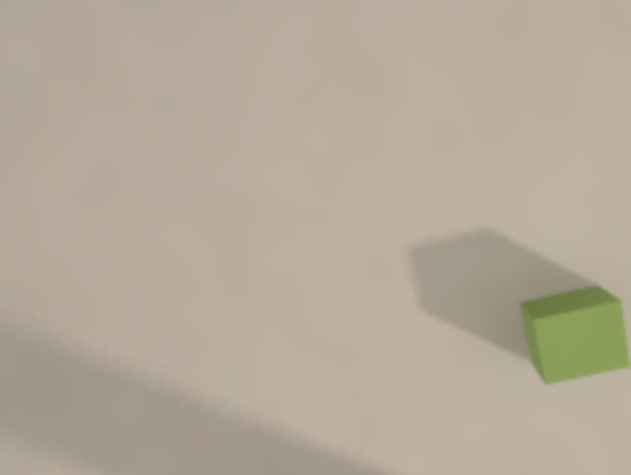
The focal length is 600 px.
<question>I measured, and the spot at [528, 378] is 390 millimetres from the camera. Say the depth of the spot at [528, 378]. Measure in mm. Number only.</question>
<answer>390</answer>
